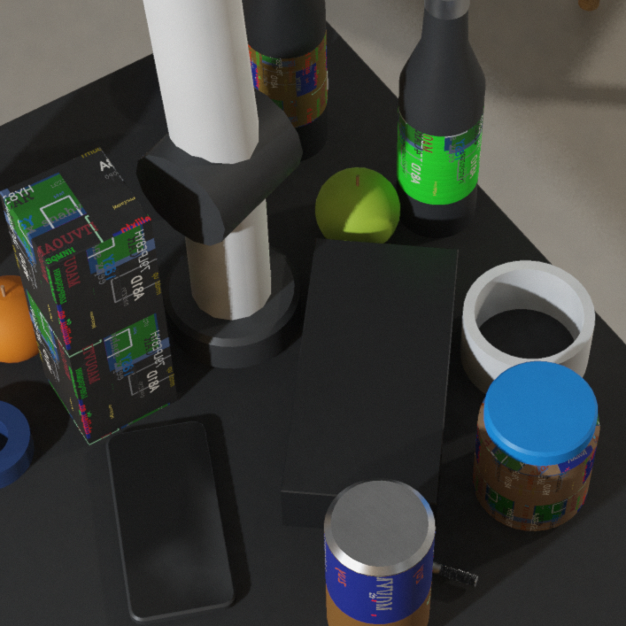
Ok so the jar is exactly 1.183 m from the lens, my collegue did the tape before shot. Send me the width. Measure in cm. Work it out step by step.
Distance ≈ 118.3 cm (given)
Edge pixels: (476, 434), (593, 457)
Size in the image = sqrt((593 - 476)^2 + (457 - 434)^2) = 119 px
Focal length ≈ 1870 px
Physical size = distance * size in the image / focal length = 118.3 * 119 / 1870 = 7.5 cm
